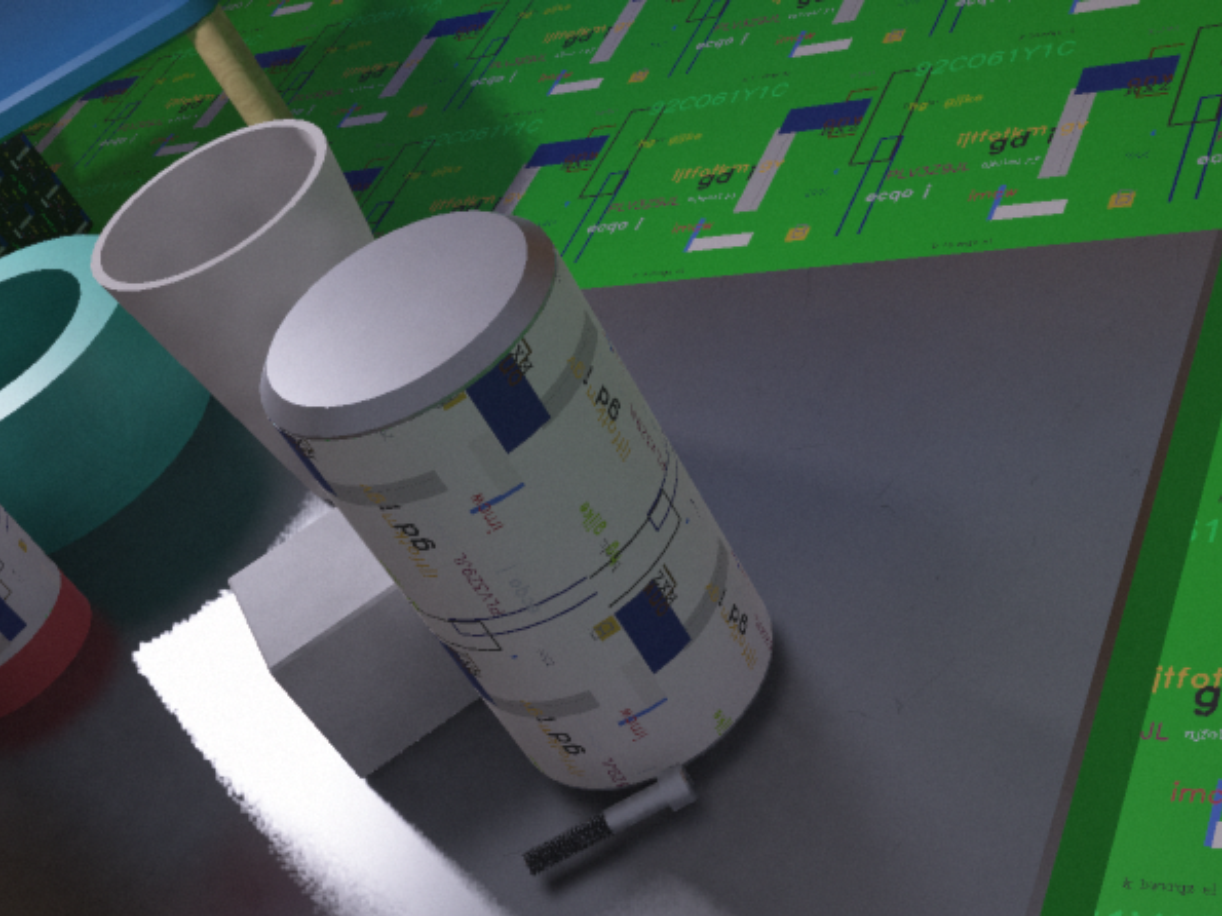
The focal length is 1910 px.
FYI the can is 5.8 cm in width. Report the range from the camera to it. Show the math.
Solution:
Actual size = 5.8 cm, as given
Opposite edges: (405, 597), (650, 410)
Apparent size = sqrt((650 - 405)^2 + (597 - 410)^2) = 308 px
Distance = focal length * actual size / apparent size = 1910 * 5.8 / 308 = 36.0 cm
